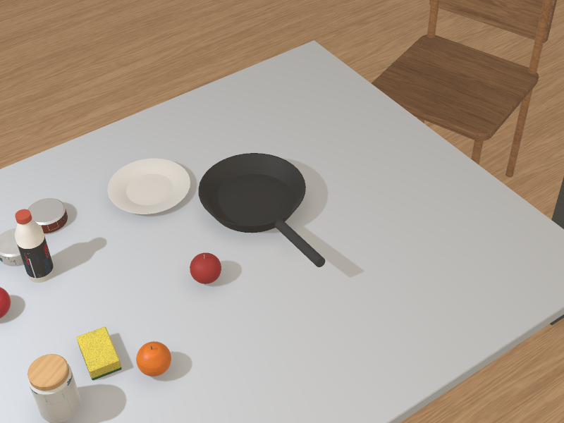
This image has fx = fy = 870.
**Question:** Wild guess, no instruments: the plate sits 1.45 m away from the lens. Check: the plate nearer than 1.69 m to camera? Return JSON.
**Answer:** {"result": false}

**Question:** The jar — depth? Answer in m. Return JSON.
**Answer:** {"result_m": 1.49}

